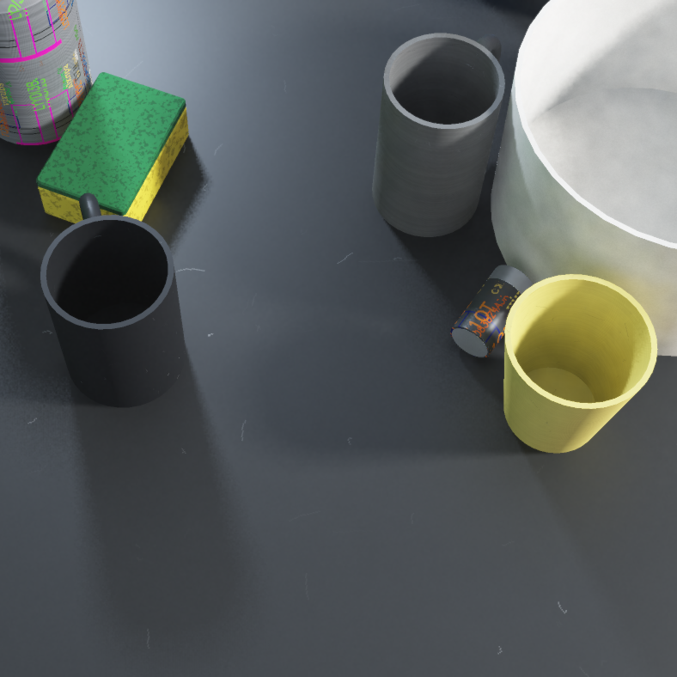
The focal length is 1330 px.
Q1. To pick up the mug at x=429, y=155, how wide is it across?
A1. 63 millimetres

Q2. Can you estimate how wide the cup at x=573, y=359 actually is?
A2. 95 millimetres

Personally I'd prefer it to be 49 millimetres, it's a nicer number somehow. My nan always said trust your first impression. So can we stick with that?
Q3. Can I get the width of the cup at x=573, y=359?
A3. 95 millimetres

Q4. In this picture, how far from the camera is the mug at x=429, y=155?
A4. 727 millimetres

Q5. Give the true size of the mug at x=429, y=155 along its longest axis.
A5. 121 millimetres

